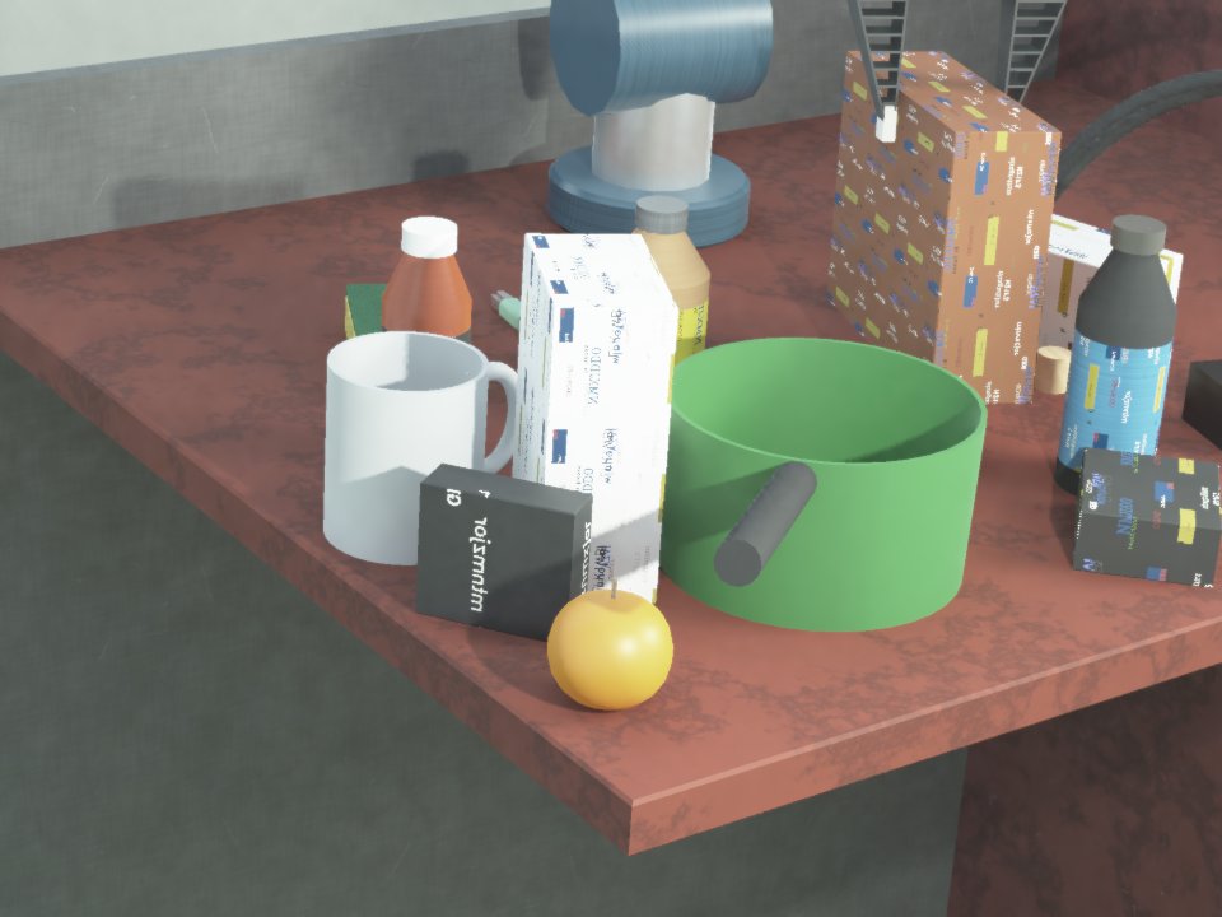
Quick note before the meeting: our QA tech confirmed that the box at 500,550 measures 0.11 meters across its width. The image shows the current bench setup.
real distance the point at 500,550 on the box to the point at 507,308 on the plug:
0.54 meters.
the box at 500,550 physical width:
0.11 meters.
